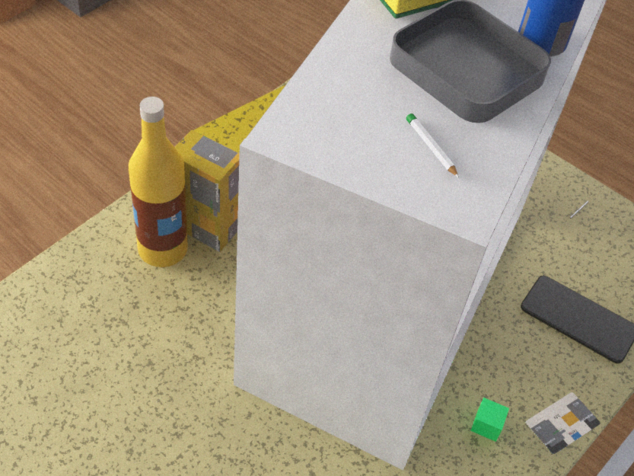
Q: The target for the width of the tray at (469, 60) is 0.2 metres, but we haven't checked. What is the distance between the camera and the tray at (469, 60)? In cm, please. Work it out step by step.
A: True size ≈ 14.2 cm
Endpoints: (418, 19), (522, 98)
Size in pixels = √((522 - 418)² + (98 - 19)²) = 131 px
Focal length ≈ 930 px
Depth = focal length · true size / size in pixels = 930 · 14.2 / 131 = 100.8 cm
